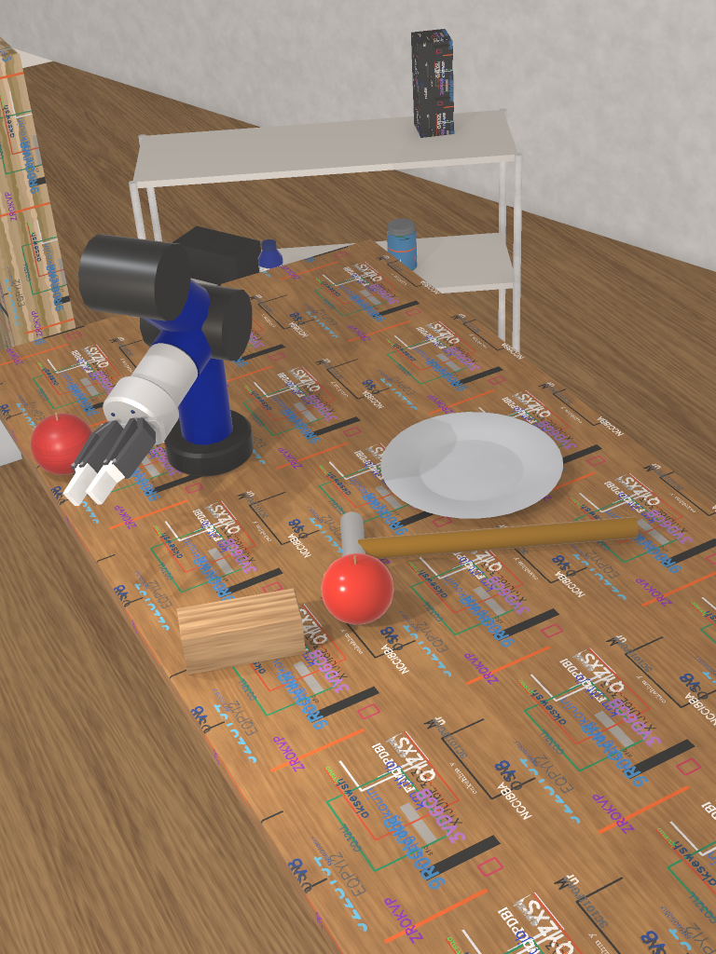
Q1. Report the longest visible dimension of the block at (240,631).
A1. 13 centimetres

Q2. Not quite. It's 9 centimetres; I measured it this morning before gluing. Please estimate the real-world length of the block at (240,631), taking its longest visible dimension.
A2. 9 centimetres

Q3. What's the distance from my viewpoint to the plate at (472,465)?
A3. 124 centimetres

